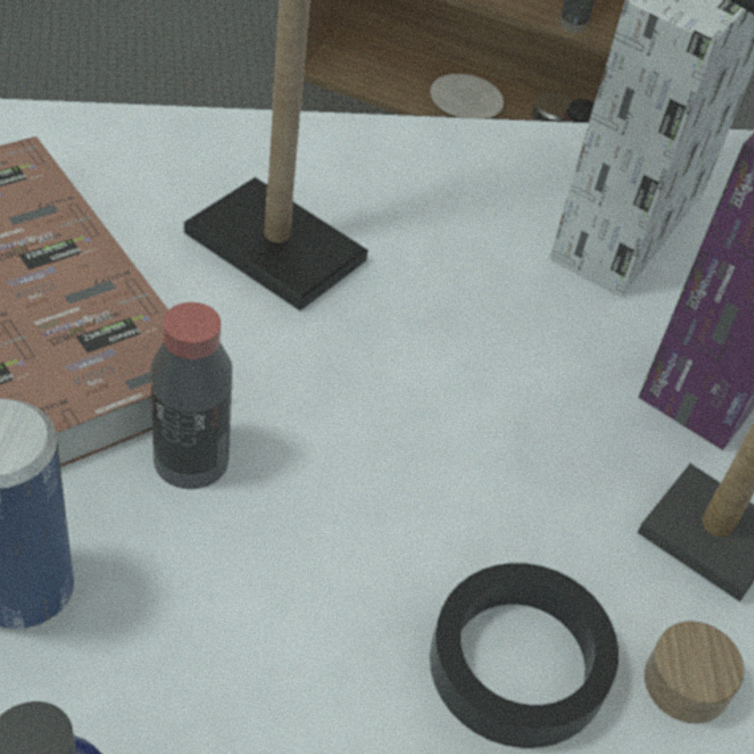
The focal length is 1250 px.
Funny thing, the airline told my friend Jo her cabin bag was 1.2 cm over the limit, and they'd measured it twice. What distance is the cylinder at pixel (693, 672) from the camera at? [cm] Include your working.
Real span ~ 5.1 cm
Edge pixels: (655, 646), (732, 698)
Span in pixels = sqrt((732 - 655)**2 + (698 - 646)**2) = 93 px
Distance from the camera = focal length * real span / span in pixels = 1250 * 5.1 / 93 = 68.5 cm
